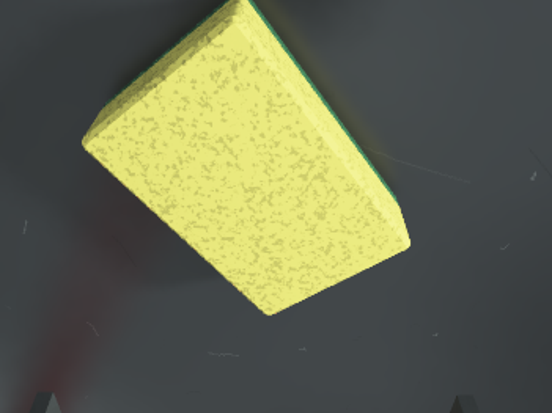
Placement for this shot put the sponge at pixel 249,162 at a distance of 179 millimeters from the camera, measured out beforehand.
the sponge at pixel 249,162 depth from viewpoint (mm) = 179
